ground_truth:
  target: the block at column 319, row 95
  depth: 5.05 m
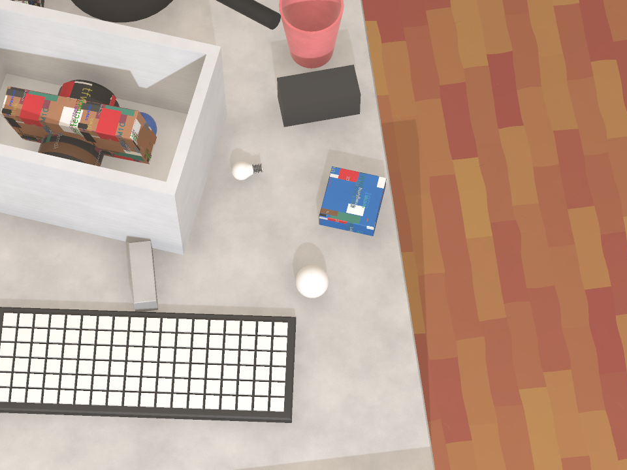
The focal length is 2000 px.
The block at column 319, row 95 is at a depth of 5.05 m.
